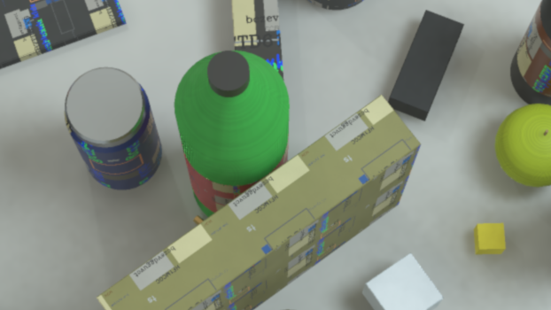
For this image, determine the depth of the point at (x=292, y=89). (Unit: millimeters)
It's 1277mm away.

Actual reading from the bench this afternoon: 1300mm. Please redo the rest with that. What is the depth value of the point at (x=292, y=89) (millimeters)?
The depth is 1300mm.

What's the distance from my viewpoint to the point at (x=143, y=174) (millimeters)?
1241mm from the camera.

